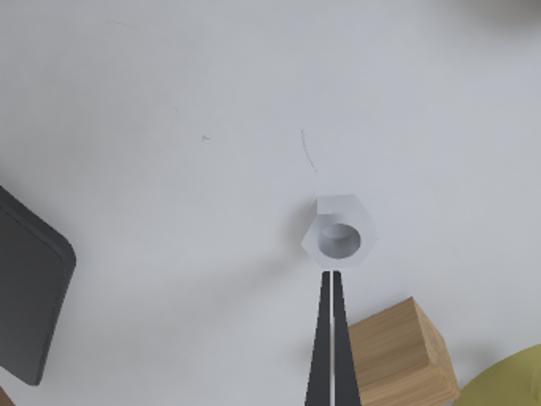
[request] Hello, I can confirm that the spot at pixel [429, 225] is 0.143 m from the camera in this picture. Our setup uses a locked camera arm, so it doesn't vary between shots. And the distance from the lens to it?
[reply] 0.143 m
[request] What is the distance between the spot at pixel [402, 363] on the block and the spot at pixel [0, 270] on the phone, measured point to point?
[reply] approximately 0.215 m
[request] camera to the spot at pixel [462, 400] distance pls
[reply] approximately 0.2 m
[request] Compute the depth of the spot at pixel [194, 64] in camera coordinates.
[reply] approximately 0.121 m
